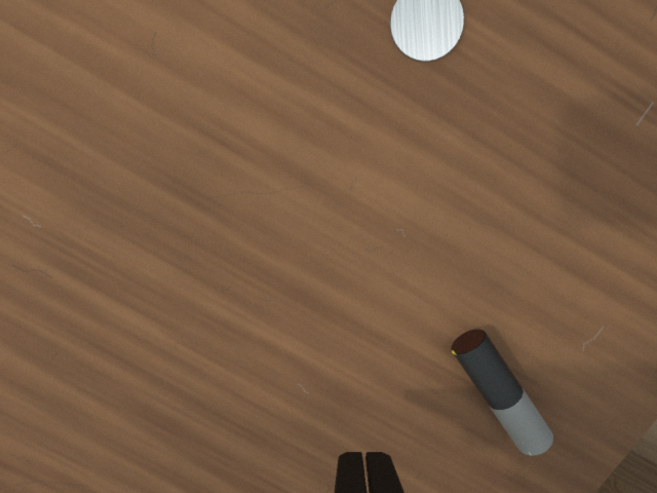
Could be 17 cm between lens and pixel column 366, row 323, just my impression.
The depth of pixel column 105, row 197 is 15 cm.
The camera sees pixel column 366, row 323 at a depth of 16 cm.
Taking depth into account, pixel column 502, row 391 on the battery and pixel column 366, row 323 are 5 cm apart.
